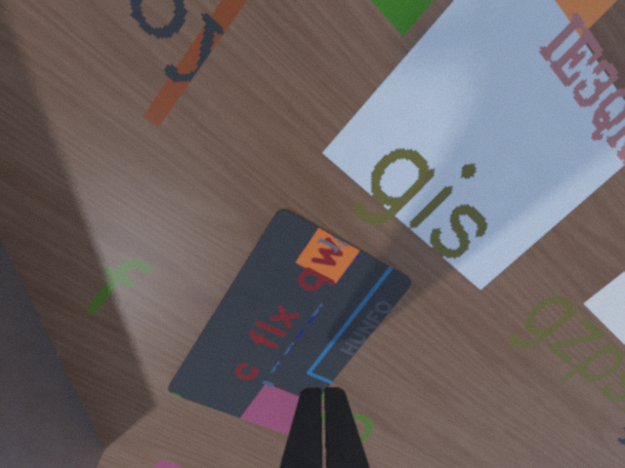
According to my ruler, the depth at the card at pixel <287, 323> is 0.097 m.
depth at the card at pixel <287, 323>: 0.097 m
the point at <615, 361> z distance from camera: 0.114 m
